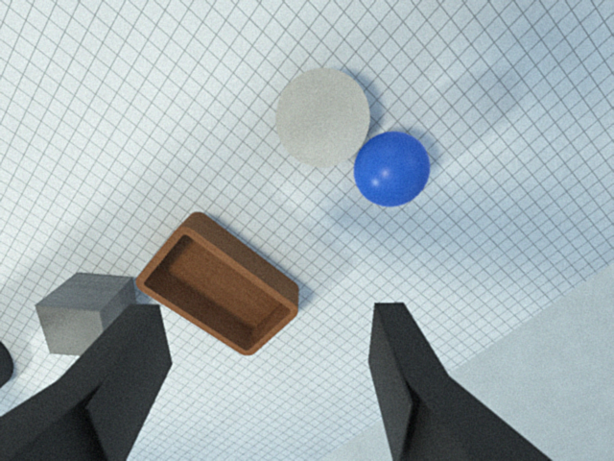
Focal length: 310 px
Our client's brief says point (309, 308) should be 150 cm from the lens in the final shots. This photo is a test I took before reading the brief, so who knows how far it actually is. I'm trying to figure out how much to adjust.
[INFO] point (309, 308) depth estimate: 24.7 cm.
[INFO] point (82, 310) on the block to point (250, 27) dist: 19.9 cm.
